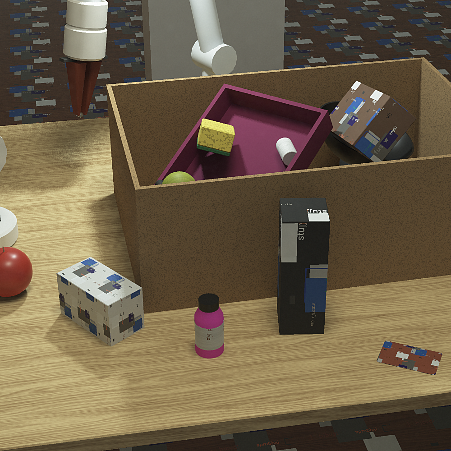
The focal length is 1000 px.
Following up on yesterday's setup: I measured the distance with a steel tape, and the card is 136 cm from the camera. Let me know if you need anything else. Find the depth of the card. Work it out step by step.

Distance ~ 136.0 cm (from the question)
Answer: 136.0 cm
